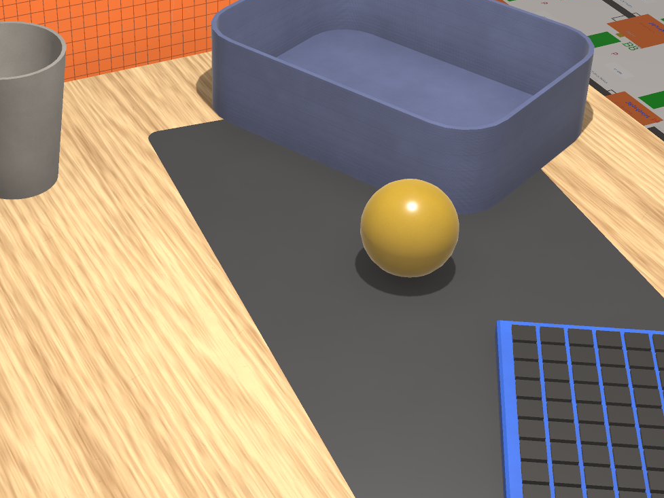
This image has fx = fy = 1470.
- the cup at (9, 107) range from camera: 1073 millimetres.
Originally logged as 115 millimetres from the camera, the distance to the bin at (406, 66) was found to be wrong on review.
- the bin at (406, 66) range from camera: 1321 millimetres.
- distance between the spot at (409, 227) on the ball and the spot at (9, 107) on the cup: 308 millimetres.
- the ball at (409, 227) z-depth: 1024 millimetres.
